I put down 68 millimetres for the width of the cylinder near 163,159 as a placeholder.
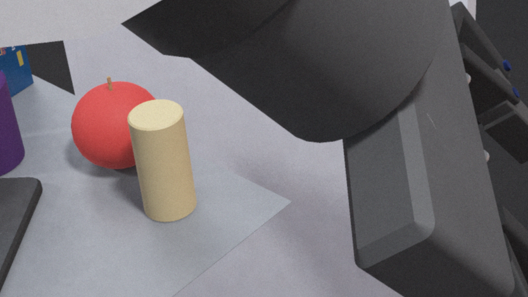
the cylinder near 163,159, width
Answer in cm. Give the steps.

Distance ≈ 58.2 cm
Opposite edges: (136, 165), (189, 156)
Span in pixels = √((189 − 136)² + (165 − 156)²) = 54 px
Focal length ≈ 950 px
True span = distance × span in pixels / focal length = 58.2 × 54 / 950 = 3.3 cm
